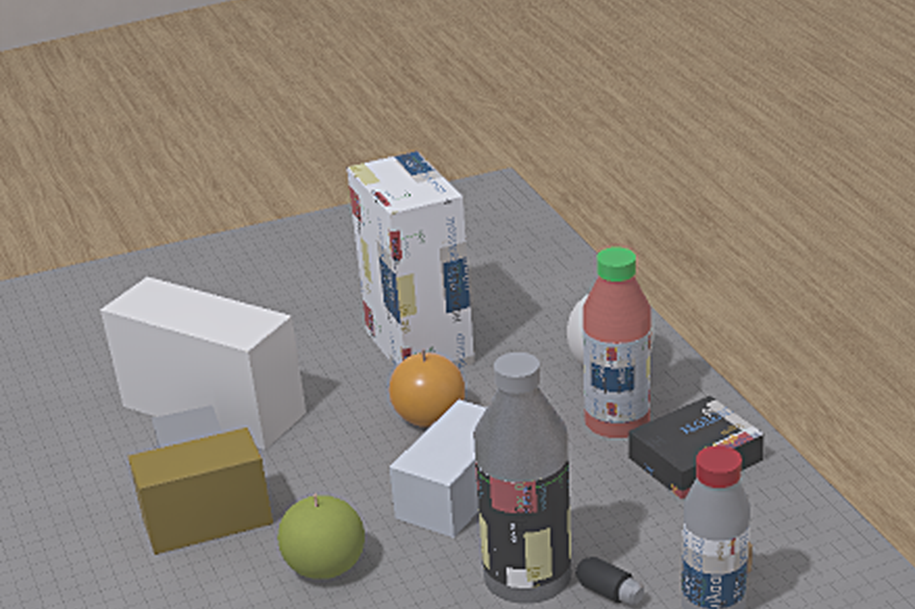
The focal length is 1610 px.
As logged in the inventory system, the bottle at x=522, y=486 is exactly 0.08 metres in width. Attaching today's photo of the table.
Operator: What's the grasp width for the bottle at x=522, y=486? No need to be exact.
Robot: 0.08 metres
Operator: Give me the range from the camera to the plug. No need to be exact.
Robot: about 1.49 metres
